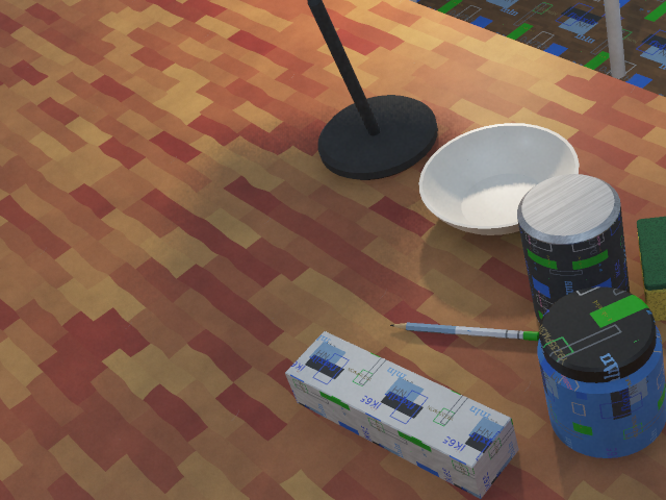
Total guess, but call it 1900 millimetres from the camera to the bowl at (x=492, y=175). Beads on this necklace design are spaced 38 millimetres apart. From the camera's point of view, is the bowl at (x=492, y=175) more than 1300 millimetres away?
Nope.
